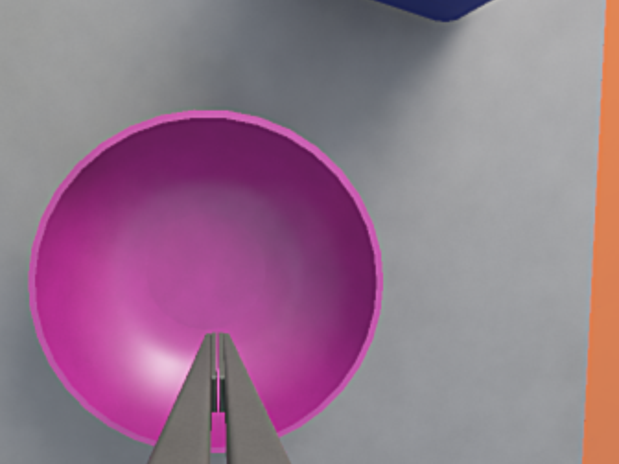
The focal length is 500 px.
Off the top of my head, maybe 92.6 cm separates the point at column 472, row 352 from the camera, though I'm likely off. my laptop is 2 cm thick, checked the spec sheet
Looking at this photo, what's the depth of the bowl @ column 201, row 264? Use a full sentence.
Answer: The camera is separated from the bowl @ column 201, row 264 by 26.1 cm.
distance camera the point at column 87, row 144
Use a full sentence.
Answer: In camera coordinates, the point at column 87, row 144 has a depth of 24.3 cm.
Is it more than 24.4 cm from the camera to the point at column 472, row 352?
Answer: yes
